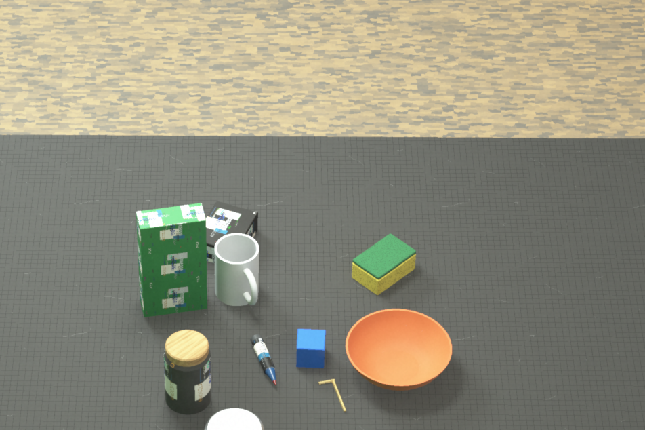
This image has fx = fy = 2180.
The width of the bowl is 0.5 feet.
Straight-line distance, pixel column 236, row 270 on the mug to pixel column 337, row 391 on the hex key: 0.8 feet.
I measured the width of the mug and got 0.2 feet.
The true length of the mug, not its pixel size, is 0.3 feet.
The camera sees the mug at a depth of 10 feet.
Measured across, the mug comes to 0.2 feet.
